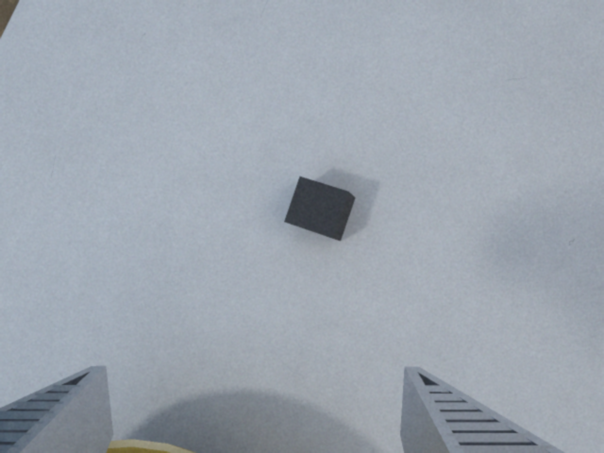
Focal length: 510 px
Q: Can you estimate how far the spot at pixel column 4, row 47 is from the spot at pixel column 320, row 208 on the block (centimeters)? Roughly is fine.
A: 23
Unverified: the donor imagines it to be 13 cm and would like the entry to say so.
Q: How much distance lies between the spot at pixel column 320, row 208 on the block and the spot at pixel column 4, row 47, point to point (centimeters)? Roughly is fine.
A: 23
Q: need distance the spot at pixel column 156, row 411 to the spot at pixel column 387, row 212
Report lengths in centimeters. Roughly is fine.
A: 16
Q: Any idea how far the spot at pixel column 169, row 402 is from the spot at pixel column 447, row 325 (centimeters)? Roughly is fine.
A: 15
